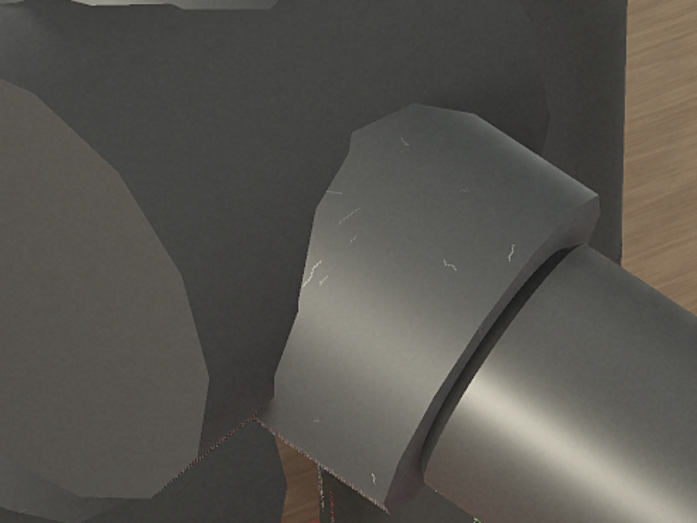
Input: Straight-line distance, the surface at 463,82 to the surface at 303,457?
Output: approximately 42.7 cm
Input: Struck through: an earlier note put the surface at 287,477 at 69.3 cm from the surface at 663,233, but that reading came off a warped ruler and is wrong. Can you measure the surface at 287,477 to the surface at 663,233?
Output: approximately 14.8 cm
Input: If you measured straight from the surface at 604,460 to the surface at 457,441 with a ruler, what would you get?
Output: approximately 2.8 cm
